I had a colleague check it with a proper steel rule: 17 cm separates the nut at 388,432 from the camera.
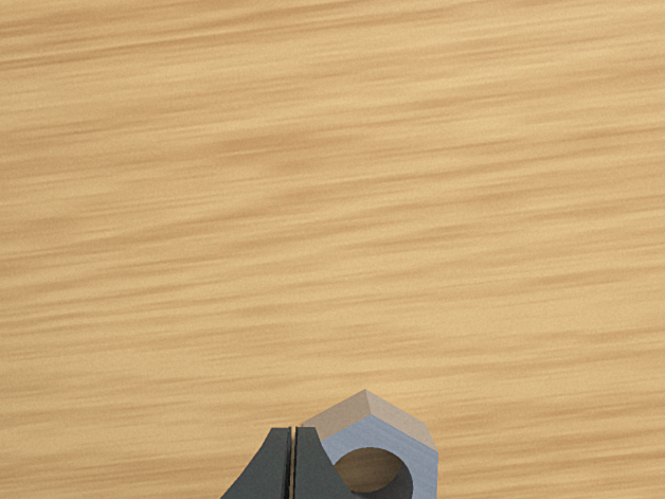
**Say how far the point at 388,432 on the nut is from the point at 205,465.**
5.9 cm

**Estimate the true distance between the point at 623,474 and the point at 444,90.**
12.7 cm

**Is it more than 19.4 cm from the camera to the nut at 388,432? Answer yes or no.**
No

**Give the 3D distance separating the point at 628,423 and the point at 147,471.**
14.5 cm

